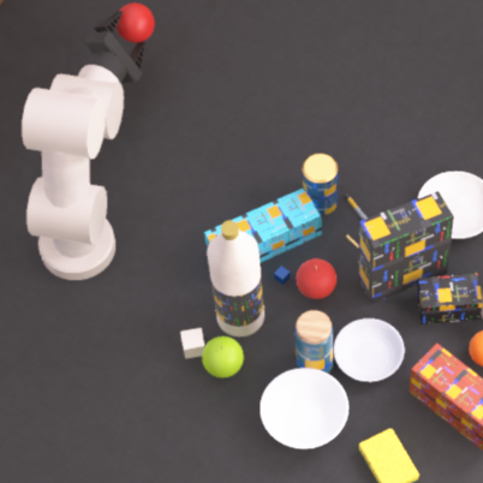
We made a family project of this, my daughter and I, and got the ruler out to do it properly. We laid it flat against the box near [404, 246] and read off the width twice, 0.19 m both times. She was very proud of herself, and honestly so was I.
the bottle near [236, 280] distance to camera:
2.66 m
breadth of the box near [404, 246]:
0.19 m
